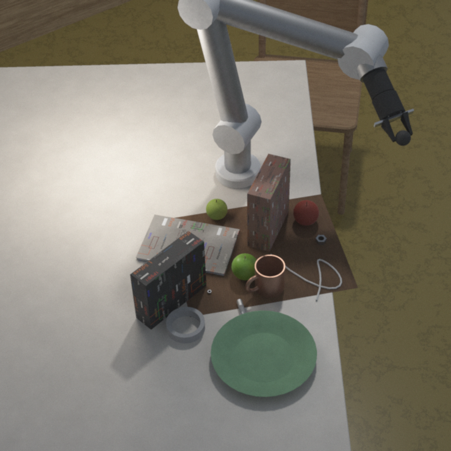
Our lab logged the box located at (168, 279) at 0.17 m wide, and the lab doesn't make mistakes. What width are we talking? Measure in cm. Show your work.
Real span ≈ 17.0 cm, as given
There's nothing to calculate: the width is 17.0 cm.
